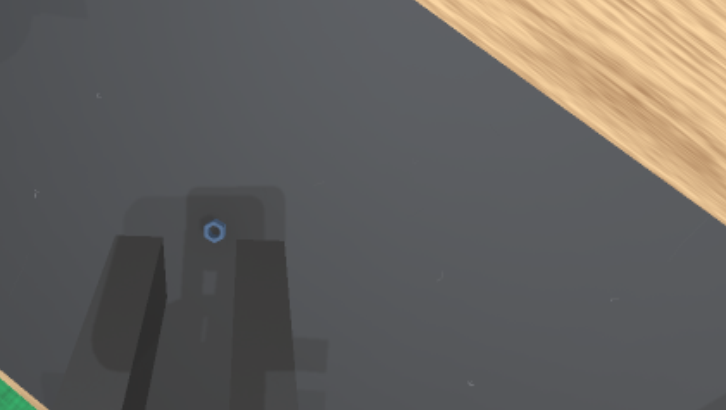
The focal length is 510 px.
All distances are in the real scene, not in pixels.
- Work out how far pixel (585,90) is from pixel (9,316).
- About 0.411m
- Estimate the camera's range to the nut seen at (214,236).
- About 0.323m
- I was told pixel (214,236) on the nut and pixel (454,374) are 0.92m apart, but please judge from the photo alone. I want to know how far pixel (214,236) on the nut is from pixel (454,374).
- About 0.175m
